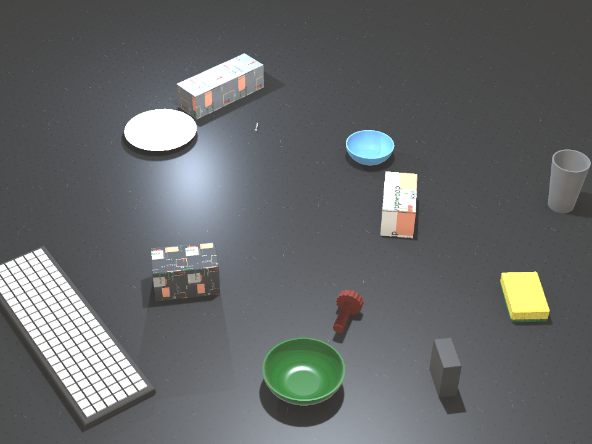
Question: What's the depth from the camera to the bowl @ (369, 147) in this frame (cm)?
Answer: 218 cm

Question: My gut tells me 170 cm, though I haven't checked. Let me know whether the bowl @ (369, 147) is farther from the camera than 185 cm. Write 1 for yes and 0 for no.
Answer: 1

